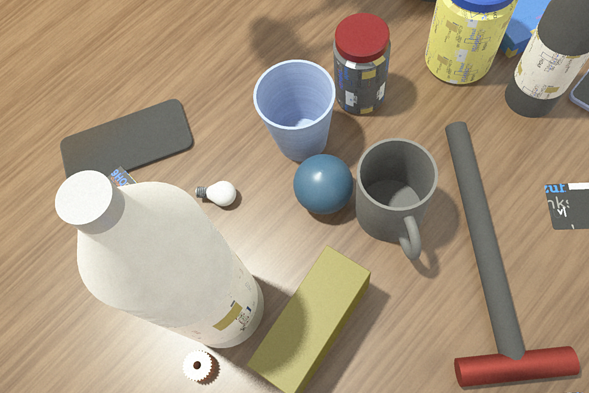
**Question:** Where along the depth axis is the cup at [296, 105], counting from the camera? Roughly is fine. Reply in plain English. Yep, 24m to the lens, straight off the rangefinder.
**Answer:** 24m can't be right. It looks like about 0.6m.

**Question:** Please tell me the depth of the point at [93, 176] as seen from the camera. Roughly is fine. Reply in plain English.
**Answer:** 0.26m or so.

